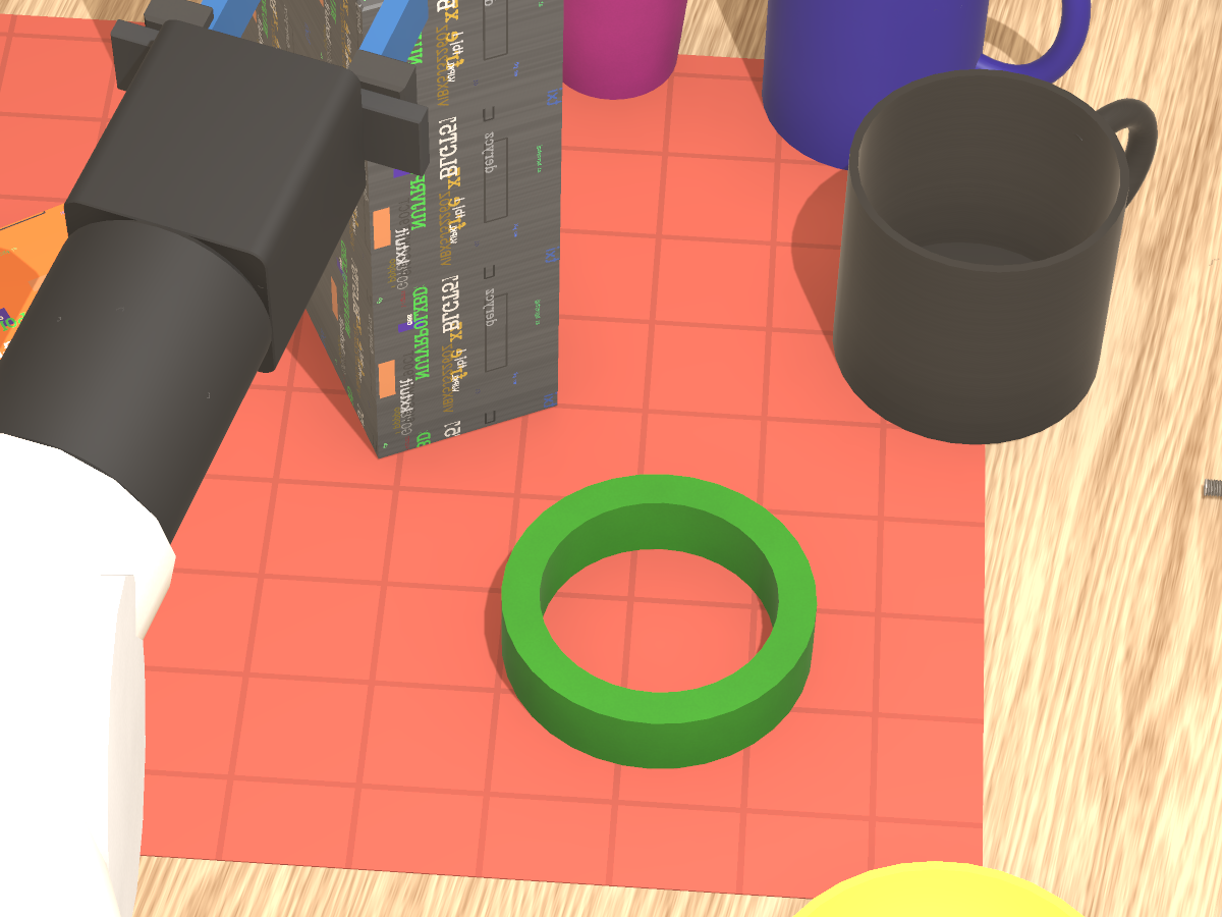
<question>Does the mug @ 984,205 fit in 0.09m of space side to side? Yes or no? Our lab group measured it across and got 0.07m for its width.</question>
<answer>yes</answer>
